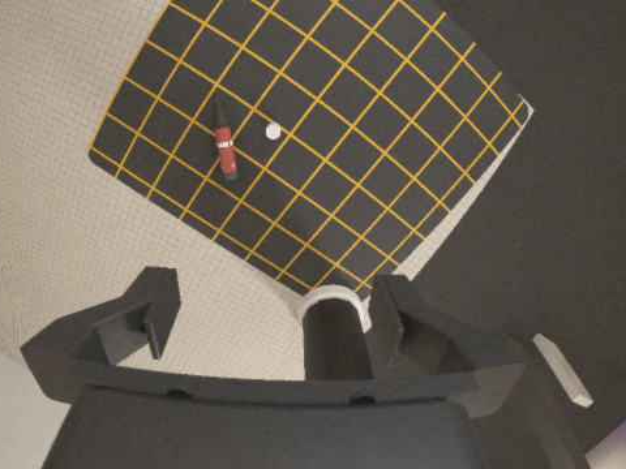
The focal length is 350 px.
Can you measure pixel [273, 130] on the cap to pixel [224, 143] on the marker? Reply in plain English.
The segment joining pixel [273, 130] on the cap and pixel [224, 143] on the marker has a length of 5 cm.
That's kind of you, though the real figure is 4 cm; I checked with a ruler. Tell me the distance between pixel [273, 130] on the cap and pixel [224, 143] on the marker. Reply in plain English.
The distance from pixel [273, 130] on the cap to pixel [224, 143] on the marker is 4 cm.
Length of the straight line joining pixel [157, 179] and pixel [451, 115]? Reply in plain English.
Between pixel [157, 179] and pixel [451, 115], the distance is 26 cm.
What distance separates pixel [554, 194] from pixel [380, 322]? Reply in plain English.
Measured point to point, pixel [554, 194] and pixel [380, 322] are 107 cm apart.
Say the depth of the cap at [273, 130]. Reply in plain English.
The camera sees the cap at [273, 130] at a depth of 26 cm.
